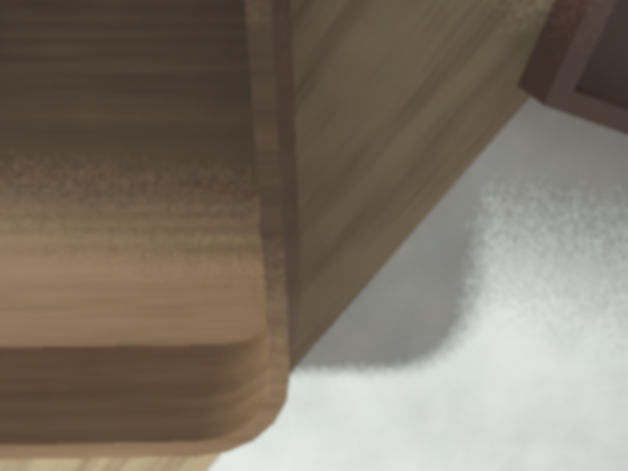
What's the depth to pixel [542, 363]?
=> approximately 23 centimetres
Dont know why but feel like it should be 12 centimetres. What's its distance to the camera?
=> approximately 23 centimetres
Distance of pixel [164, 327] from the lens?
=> approximately 22.5 centimetres
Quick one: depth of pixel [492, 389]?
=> approximately 23.5 centimetres
